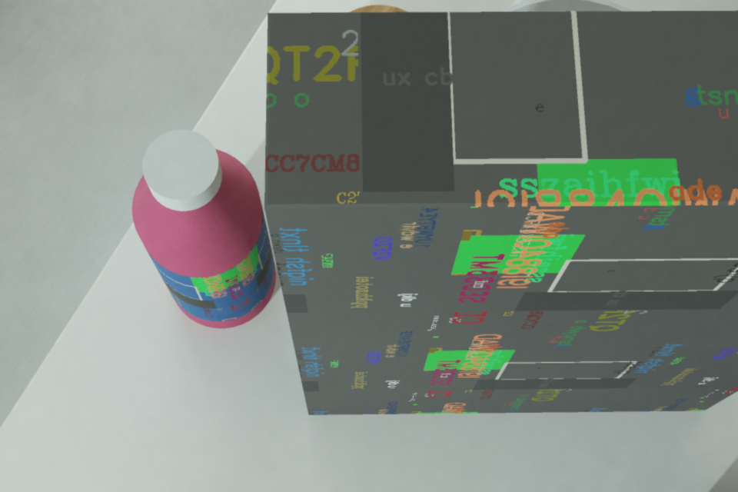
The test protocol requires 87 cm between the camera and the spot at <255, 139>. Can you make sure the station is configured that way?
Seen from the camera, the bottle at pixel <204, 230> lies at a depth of 47 cm.
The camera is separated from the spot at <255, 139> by 62 cm.
